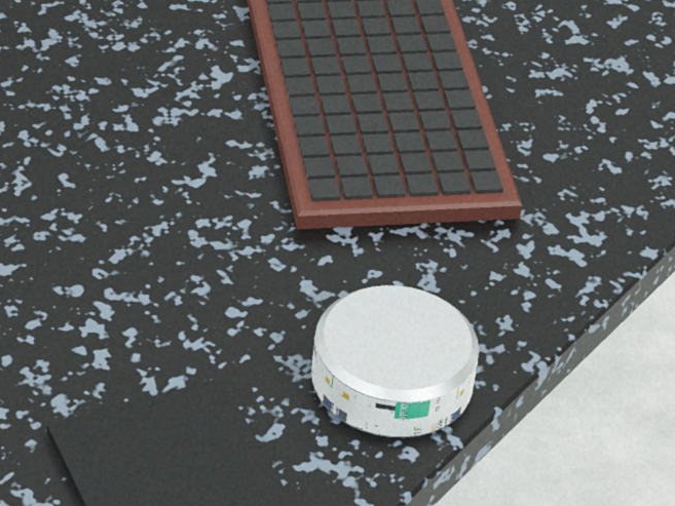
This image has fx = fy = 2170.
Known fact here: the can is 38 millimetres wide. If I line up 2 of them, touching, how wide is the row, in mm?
That comes to 76 millimetres.
